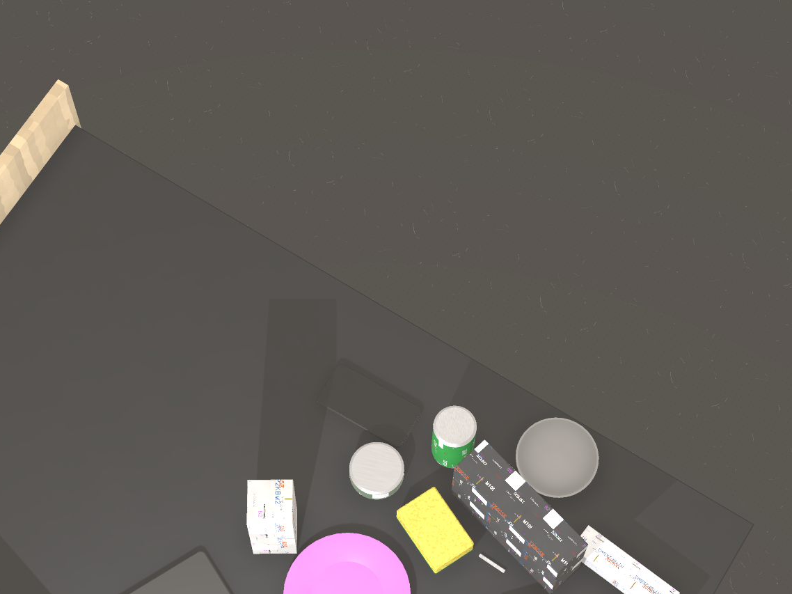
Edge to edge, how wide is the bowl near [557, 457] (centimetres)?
Close to 13 cm.

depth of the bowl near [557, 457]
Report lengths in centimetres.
Its depth is about 331 cm.

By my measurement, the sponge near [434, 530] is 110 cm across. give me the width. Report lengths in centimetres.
About 8 cm, going by the photo. Is 110 cm a typo?

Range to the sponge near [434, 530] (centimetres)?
Its depth is about 323 cm.

